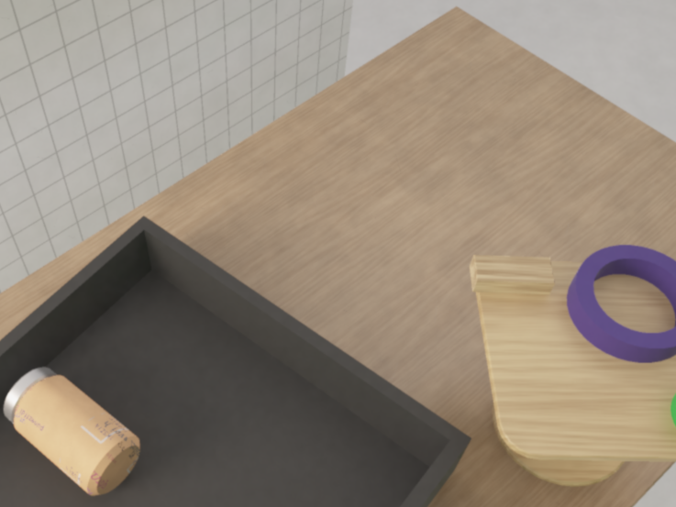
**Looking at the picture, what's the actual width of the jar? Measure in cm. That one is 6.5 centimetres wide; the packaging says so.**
6.5

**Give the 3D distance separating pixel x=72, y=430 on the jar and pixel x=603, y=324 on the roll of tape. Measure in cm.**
46.5

